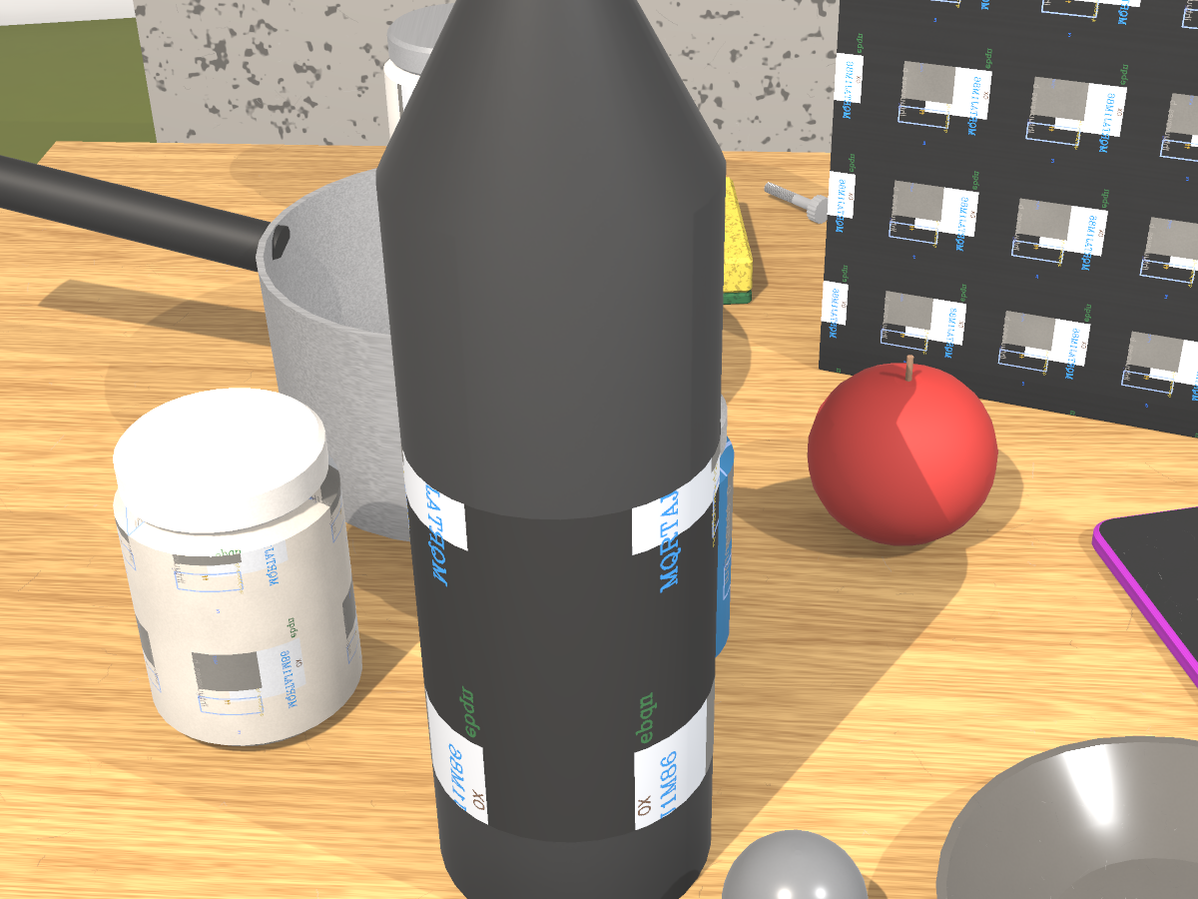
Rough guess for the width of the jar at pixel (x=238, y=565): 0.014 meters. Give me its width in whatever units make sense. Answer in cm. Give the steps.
Depth ≈ 57.8 cm
Opposite edges: (128, 581), (348, 553)
Apparent span = sqrt((348 - 128)^2 + (581 - 553)^2) = 222 px
Focal length ≈ 1740 px
Real span = depth * apparent span / focal length = 57.8 * 222 / 1740 = 7.4 cm
